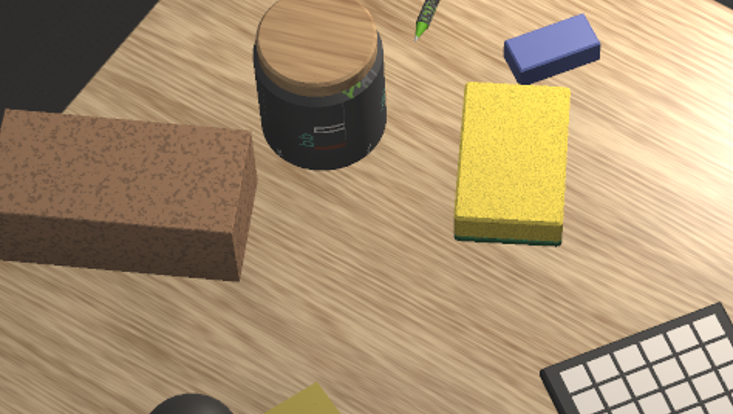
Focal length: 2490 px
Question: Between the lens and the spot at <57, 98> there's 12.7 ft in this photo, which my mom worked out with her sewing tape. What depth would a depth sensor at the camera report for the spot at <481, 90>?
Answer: The camera is 7.6 ft from the spot at <481, 90>.

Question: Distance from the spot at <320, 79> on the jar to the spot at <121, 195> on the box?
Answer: Straight line: 0.7 ft.

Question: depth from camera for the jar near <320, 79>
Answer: Depth: 7.3 ft.

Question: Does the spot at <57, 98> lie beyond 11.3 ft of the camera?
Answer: yes

